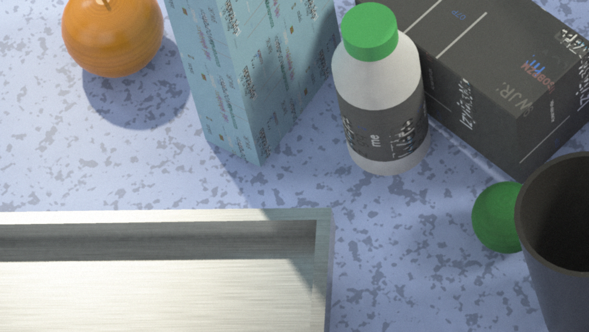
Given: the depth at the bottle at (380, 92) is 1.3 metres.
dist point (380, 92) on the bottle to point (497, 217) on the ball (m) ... 0.1
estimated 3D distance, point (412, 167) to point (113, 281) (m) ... 0.2
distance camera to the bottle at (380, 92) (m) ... 1.3
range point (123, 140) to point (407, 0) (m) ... 0.2
